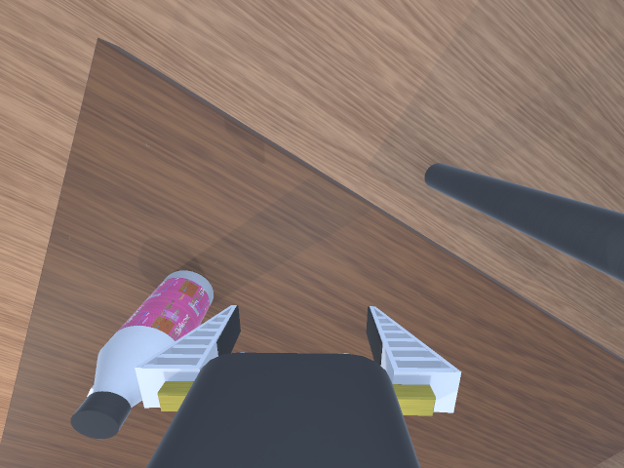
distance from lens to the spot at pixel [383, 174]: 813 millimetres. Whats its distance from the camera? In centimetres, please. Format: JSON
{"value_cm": 81.3}
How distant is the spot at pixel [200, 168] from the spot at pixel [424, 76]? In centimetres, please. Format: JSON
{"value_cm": 74.3}
